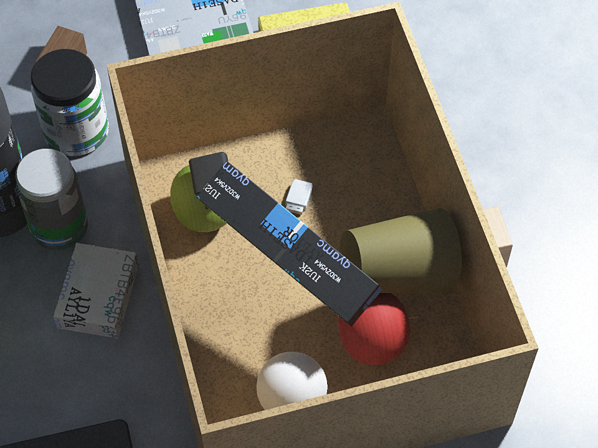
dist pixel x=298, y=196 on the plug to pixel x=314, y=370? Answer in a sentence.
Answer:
They're about 24 centimetres apart.
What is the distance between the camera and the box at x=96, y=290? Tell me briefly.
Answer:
Somewhere near 140 centimetres.
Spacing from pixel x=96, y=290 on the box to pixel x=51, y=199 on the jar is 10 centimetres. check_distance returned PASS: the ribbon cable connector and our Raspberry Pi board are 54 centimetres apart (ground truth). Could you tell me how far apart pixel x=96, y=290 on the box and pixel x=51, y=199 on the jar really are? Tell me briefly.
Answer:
10 centimetres
